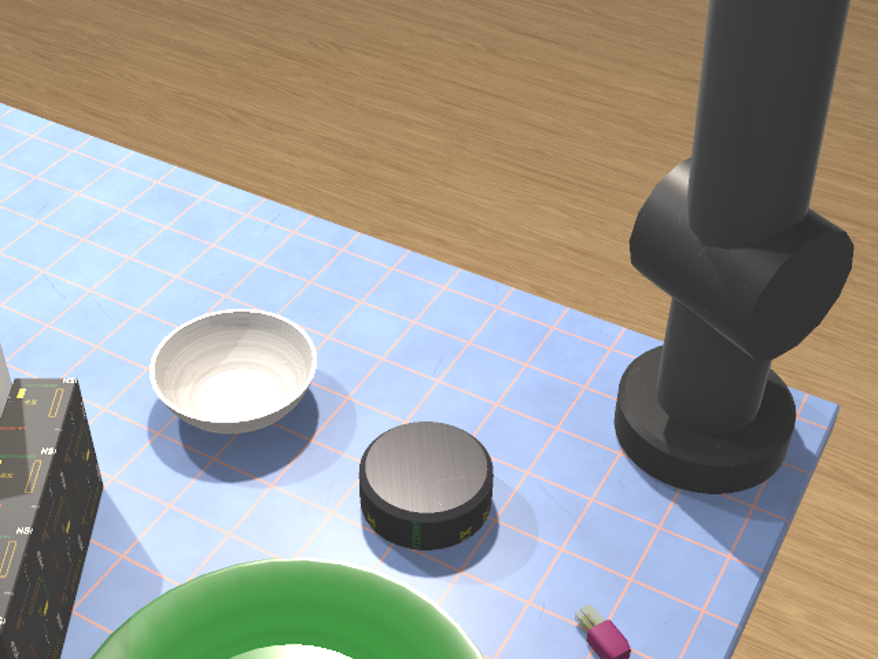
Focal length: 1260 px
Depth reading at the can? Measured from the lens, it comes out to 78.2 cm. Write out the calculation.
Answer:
Depth ≈ 78.2 cm (from the question)
Answer: 78.2 cm
